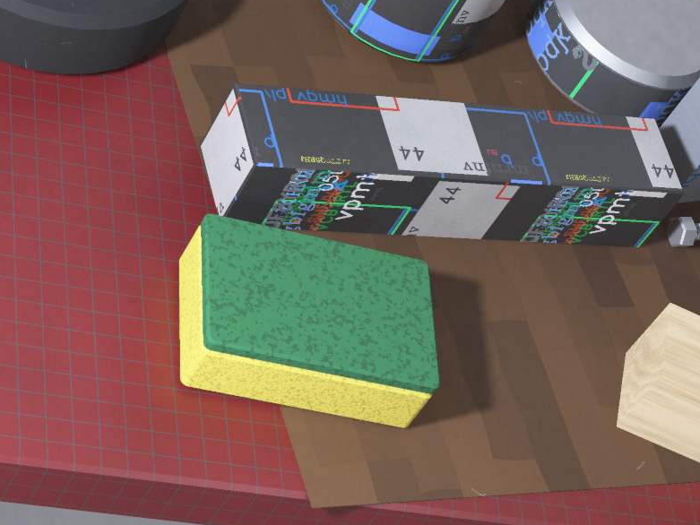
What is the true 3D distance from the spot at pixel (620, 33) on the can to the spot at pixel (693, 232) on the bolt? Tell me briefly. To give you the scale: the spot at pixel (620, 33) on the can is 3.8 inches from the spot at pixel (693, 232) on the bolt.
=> I get 3.8 inches.
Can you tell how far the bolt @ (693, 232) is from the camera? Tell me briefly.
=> 38.2 inches from the camera.
